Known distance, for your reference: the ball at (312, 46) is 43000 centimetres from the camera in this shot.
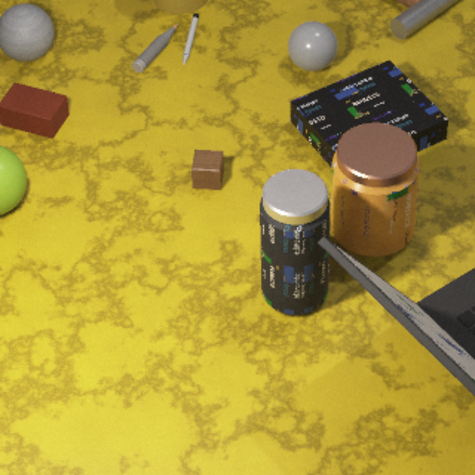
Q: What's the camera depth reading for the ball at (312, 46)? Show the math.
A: 43000 centimetres can't be right, so I'll go by the picture.
True size ≈ 5.5 cm
Edges: (295, 63), (330, 29)
Size in the image = √((330 - 295)² + (63 - 29)²) = 49 px
Focal length ≈ 1570 px
Depth = focal length × true size / size in the image = 1570 × 5.5 / 49 = 176.2 cm
